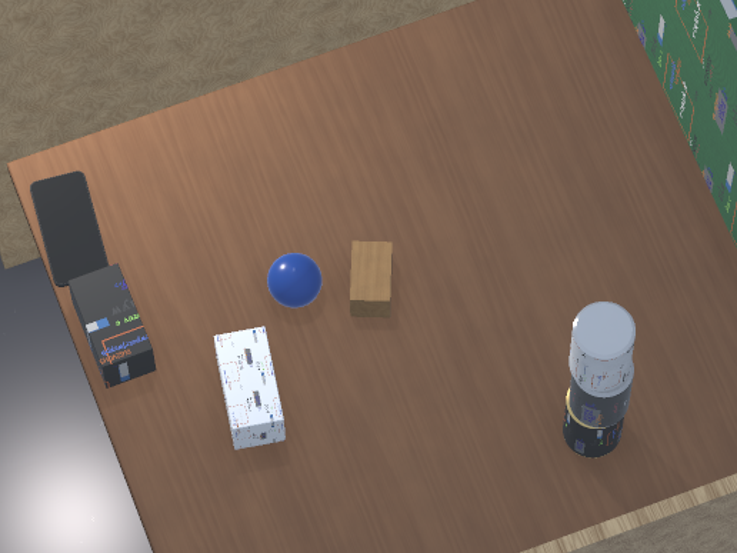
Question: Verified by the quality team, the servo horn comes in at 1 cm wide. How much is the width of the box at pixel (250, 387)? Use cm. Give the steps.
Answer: Distance: about 451.3 cm
Opposite edges: (225, 392), (275, 383)
Apparent size = sqrt((275 - 225)^2 + (392 - 383)^2) = 51 px
Focal length: about 3610 px
Actual size = distance * apparent size / focal length = 451.3 * 51 / 3610 = 6.4 cm
